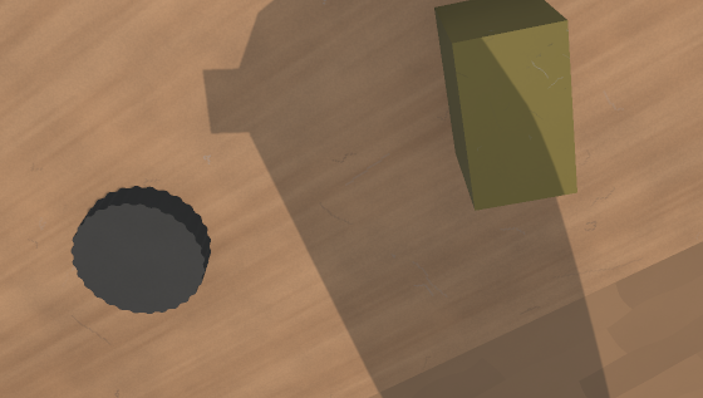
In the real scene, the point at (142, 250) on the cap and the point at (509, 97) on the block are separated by 14.5 cm, point to point.
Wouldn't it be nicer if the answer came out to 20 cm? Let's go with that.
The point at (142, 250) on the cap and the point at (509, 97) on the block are 14.5 cm apart.
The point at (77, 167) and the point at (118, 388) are 11.1 cm apart.
